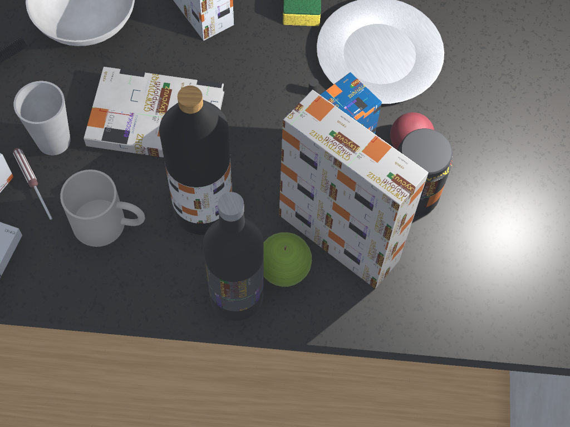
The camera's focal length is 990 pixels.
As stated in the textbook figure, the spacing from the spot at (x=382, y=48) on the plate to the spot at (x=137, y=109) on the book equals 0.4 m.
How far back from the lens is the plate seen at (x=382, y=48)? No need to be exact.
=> ~1.6 m
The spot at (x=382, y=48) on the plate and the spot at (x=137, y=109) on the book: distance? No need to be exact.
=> 0.4 m
